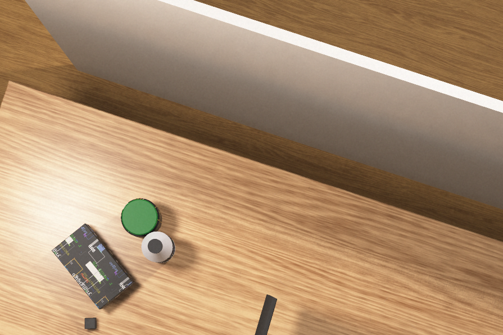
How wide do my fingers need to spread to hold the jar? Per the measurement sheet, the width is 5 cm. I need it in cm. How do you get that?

Physical size = 5.0 cm (from the question)
So the width is 5.0 cm.
